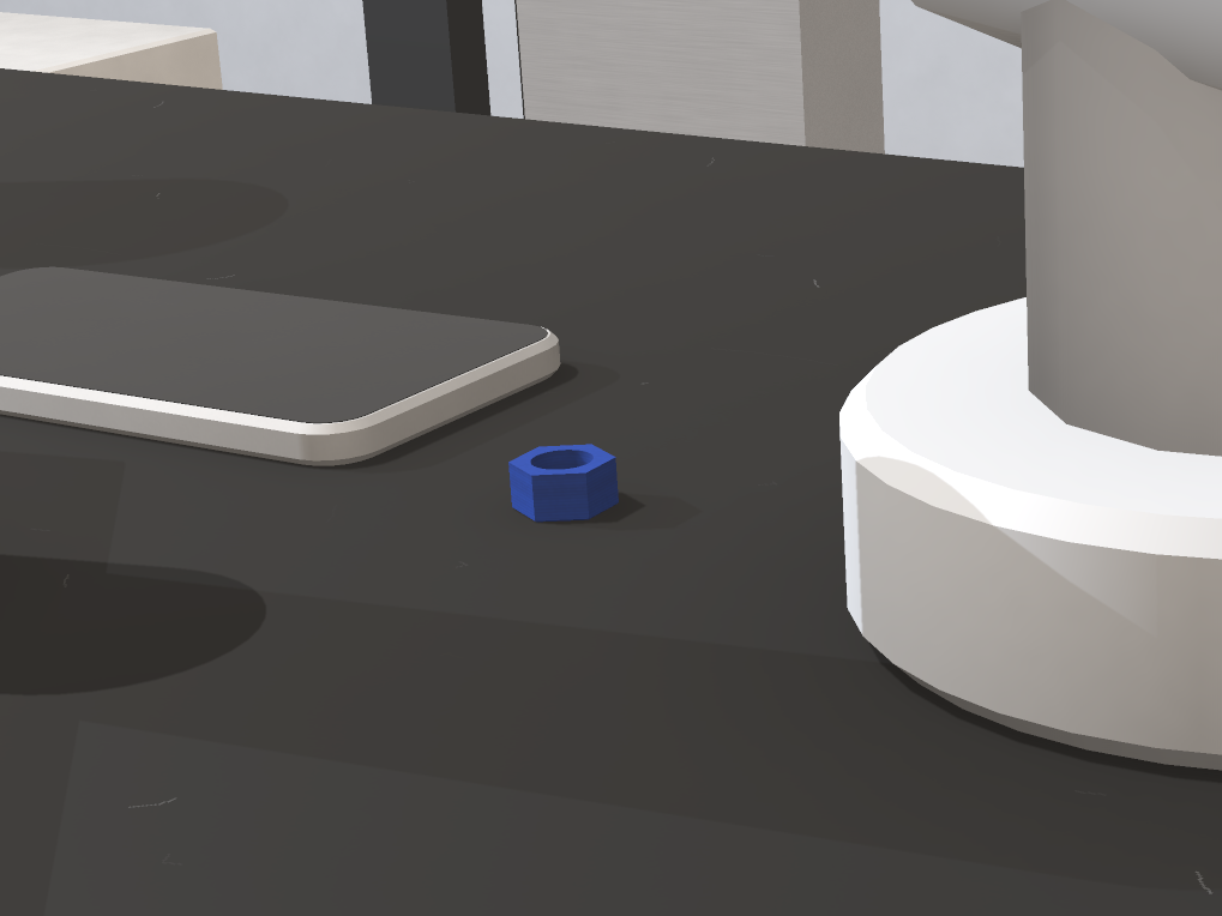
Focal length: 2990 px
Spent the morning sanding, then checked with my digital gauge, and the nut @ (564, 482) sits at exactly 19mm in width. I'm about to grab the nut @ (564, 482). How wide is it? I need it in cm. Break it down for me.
Actual size = 1.9 cm (as stated)
So the width is 1.9 cm.
